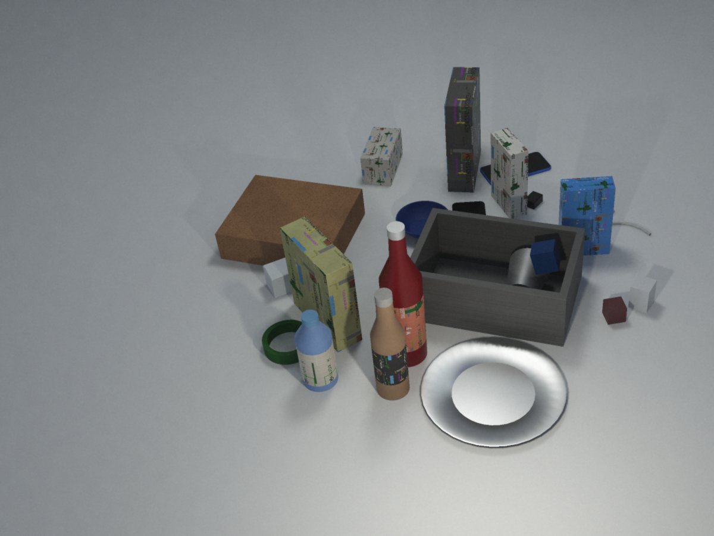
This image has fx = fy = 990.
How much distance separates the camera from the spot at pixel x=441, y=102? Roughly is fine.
Approximately 8 feet.
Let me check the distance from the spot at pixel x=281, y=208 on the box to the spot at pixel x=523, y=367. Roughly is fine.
Approximately 2 feet.
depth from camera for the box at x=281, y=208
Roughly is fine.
Approximately 7 feet.
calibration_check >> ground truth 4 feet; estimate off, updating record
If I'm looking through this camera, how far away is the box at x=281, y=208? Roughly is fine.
4 feet.
